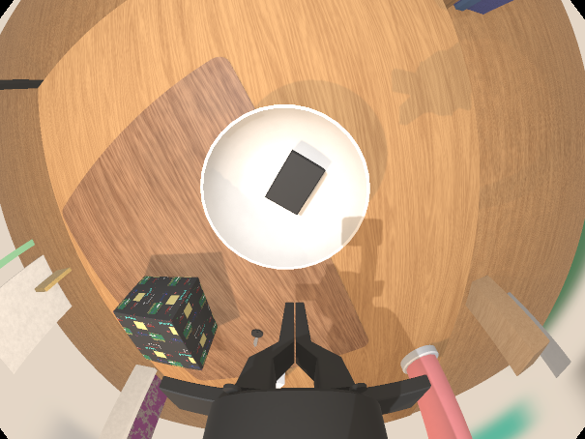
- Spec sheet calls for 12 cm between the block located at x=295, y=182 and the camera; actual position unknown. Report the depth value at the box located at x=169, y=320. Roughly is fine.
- 21 cm
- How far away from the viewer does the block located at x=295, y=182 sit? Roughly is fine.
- 22 cm
